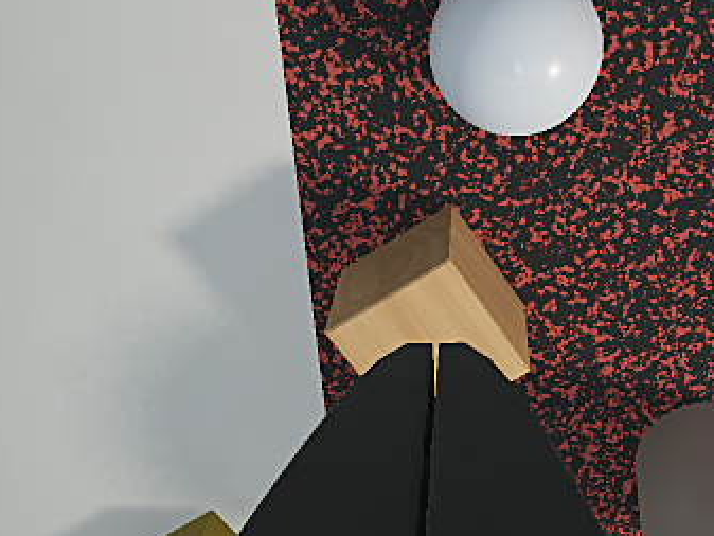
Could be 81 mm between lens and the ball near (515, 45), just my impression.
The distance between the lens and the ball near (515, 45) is 222 mm.
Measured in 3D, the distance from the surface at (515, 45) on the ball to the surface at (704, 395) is 142 mm.
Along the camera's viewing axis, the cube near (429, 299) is 255 mm out.
